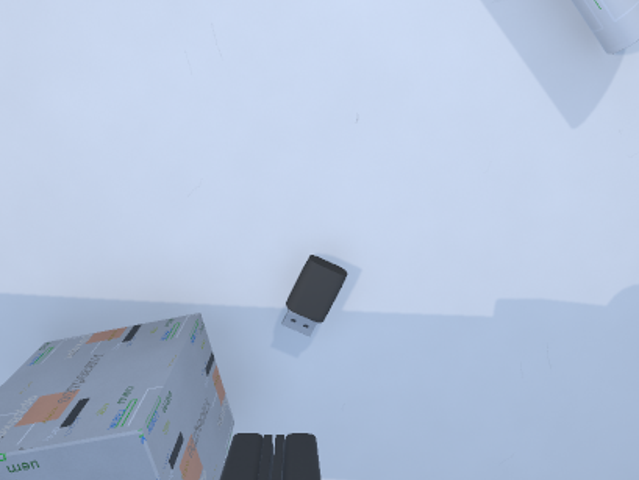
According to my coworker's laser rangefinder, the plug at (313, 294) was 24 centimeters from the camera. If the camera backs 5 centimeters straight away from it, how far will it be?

29 centimeters.

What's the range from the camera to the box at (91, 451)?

17.3 centimeters.

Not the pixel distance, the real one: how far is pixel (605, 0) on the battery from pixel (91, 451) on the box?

22.7 centimeters.

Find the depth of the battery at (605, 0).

19.8 centimeters.

